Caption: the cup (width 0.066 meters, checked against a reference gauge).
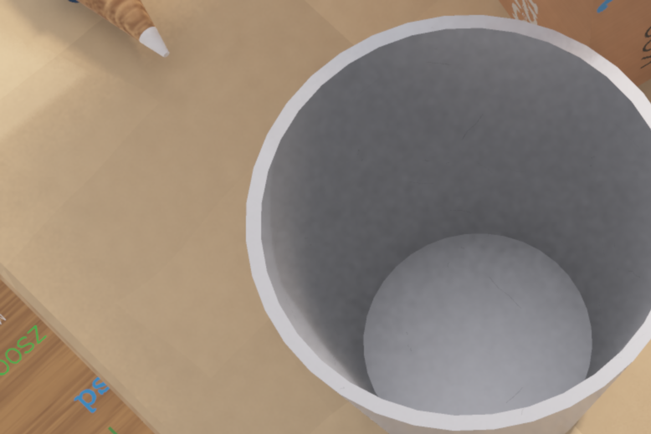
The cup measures 0.066 meters across.
